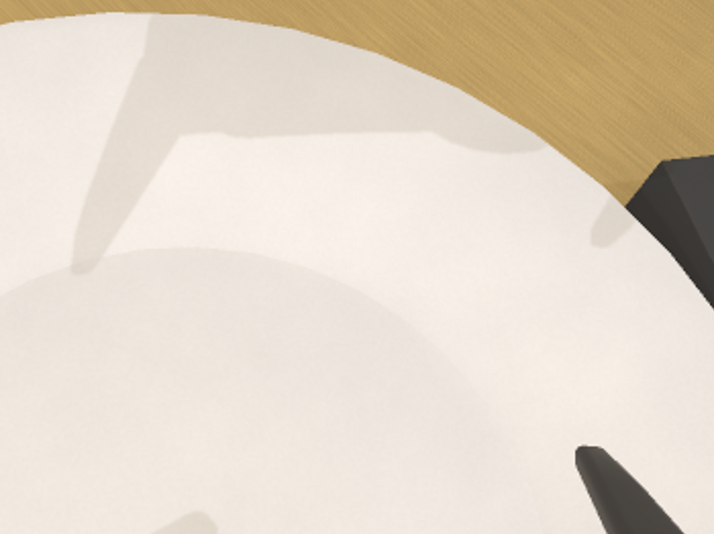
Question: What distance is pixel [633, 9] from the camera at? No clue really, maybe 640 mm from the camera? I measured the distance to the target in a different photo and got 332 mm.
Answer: 293 mm.

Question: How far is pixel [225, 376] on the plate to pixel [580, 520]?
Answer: 72 mm.

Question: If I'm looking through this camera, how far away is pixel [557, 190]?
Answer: 226 mm.

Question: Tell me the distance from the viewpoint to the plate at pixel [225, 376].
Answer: 204 mm.

